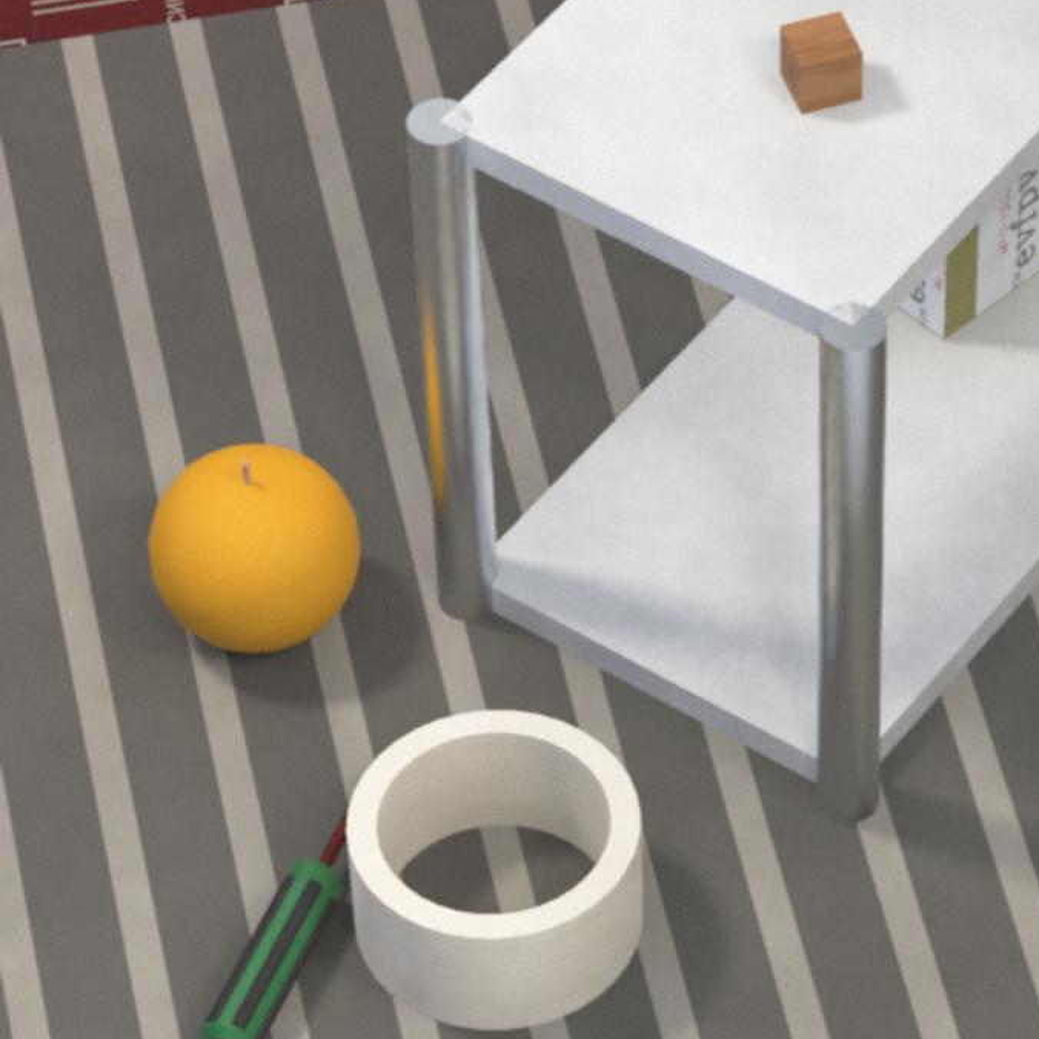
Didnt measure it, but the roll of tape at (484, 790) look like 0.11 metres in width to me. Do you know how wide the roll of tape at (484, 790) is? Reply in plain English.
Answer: 0.09 metres, roughly.
